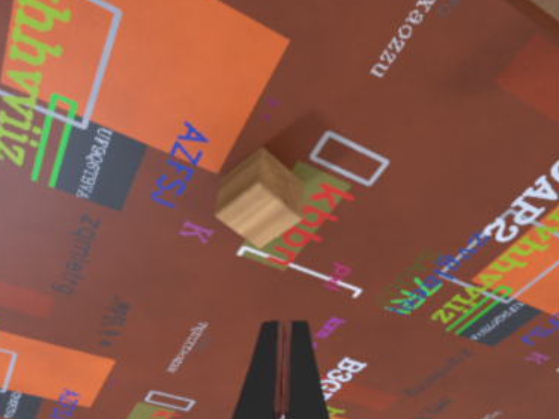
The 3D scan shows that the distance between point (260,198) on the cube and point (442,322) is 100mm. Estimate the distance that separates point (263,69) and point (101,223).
about 72mm
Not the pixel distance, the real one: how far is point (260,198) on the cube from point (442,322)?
100mm
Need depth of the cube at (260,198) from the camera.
about 128mm
